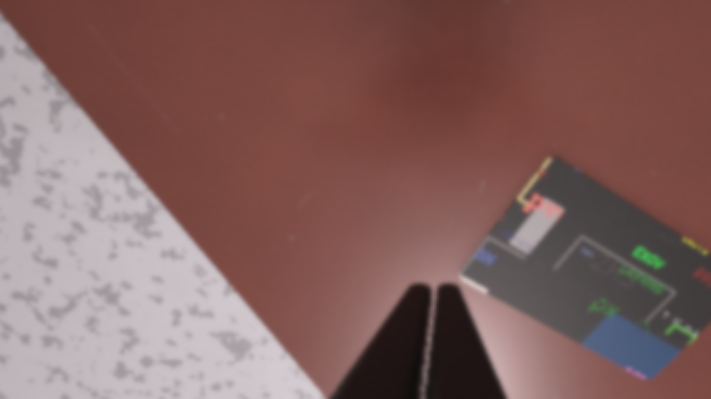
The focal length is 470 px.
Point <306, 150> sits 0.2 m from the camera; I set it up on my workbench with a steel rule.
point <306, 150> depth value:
0.2 m.
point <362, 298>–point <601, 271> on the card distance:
0.109 m.
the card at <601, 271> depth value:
0.196 m.
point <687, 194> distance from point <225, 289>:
0.21 m.
